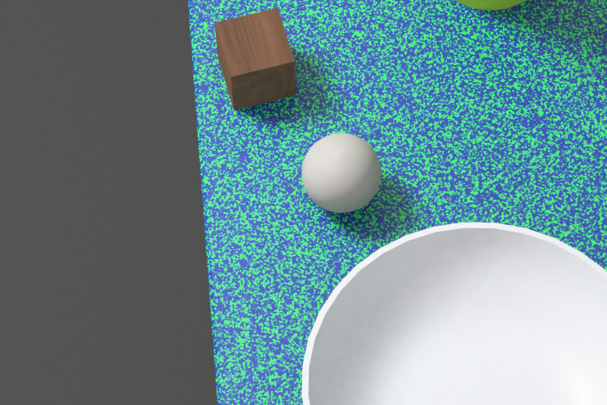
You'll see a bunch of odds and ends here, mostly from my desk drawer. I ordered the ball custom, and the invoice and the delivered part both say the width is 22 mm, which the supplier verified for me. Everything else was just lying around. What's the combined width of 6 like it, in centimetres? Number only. 13.2
